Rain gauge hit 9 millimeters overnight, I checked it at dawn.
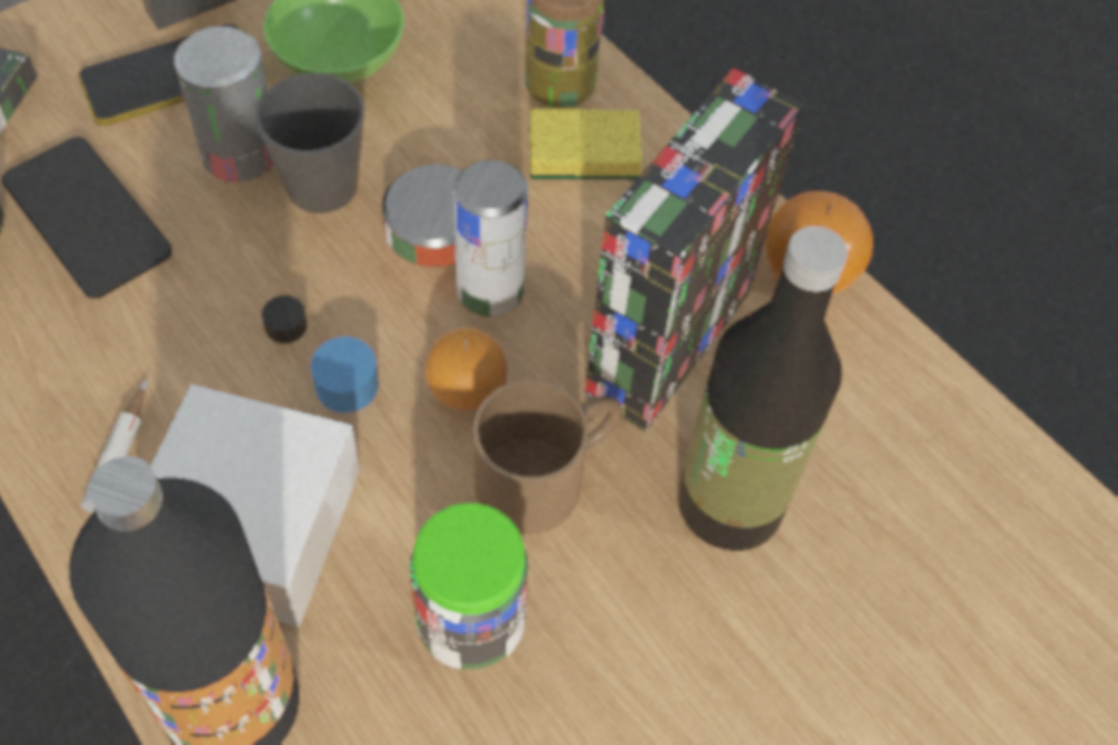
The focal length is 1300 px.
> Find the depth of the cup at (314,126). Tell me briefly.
The cup at (314,126) sits about 1078 millimeters away.
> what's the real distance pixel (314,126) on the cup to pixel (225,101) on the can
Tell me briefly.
Around 92 millimeters.
